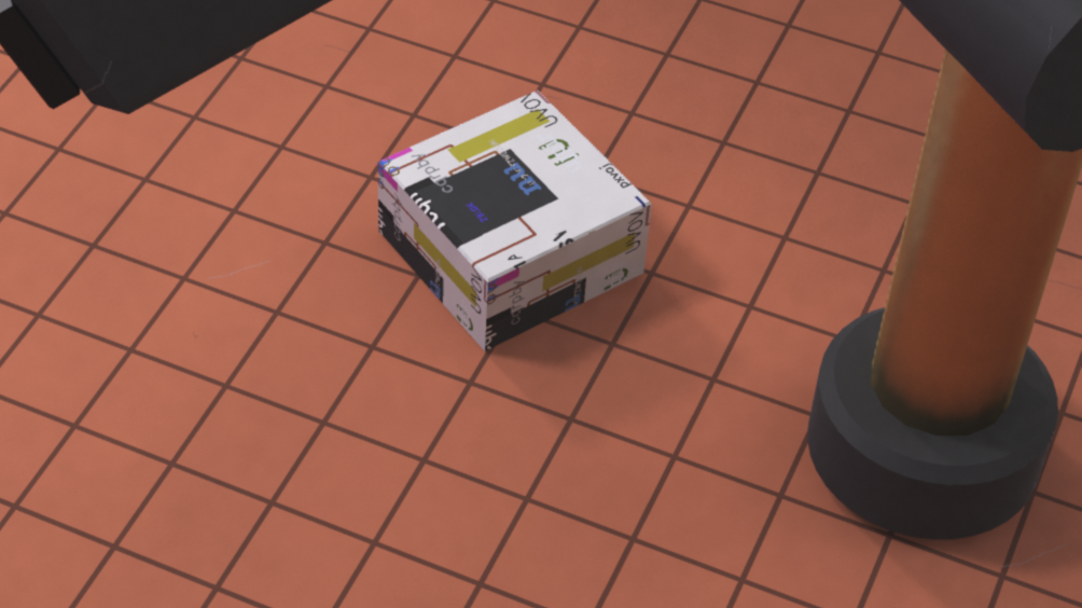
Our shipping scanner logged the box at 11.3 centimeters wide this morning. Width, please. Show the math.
Actual size = 11.3 cm (from the question)
No estimate is needed, so the answer is 11.3 cm.
